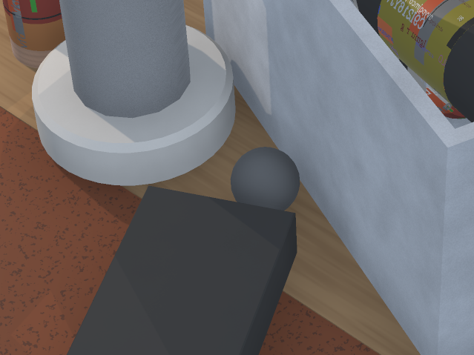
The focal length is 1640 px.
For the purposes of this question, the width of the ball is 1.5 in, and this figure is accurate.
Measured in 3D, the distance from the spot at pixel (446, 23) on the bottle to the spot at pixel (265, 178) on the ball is 5.6 in.
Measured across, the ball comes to 1.5 in.
